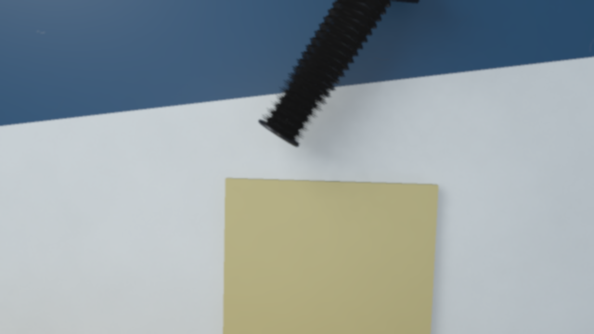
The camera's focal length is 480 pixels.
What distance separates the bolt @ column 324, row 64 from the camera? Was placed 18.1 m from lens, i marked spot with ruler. 18.1 m can't be right. It looks like about 18.1cm.
